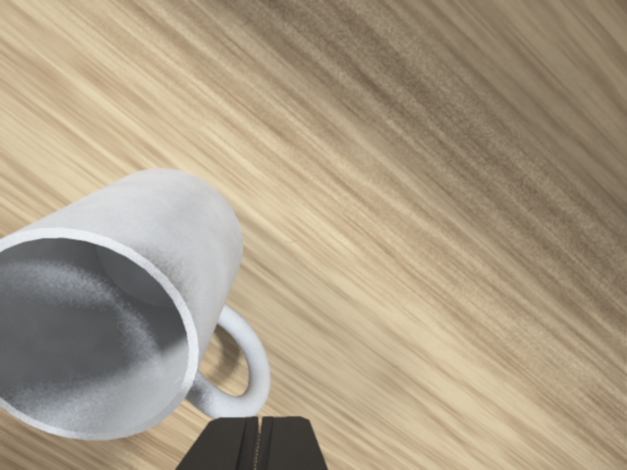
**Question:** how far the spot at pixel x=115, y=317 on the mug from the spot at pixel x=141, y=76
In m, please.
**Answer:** 0.113 m

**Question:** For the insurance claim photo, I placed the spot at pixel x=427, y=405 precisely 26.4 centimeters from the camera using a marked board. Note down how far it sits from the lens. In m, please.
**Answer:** 0.264 m

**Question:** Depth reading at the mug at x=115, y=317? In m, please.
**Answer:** 0.216 m

